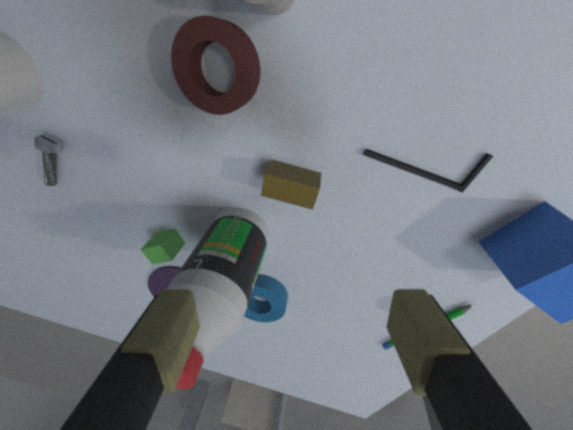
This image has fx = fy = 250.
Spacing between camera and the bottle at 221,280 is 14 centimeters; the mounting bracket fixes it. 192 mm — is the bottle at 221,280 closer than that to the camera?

yes

